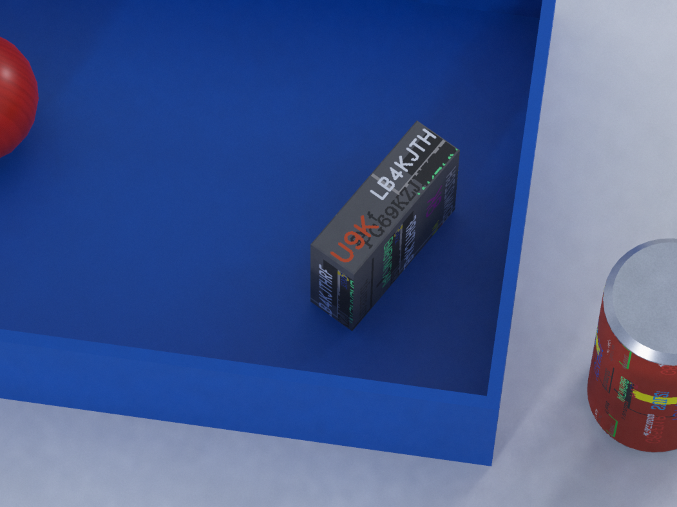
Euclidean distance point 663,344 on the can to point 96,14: 0.4 meters.
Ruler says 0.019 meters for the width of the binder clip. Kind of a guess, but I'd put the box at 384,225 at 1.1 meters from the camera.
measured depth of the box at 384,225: 1.9 meters.
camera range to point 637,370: 1.8 meters.
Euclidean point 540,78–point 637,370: 0.2 meters.
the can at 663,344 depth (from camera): 1.8 meters.
